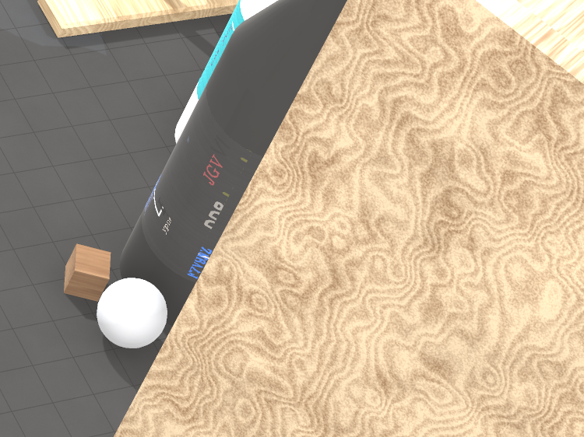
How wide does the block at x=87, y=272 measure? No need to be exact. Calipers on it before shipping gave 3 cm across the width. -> 3 cm.
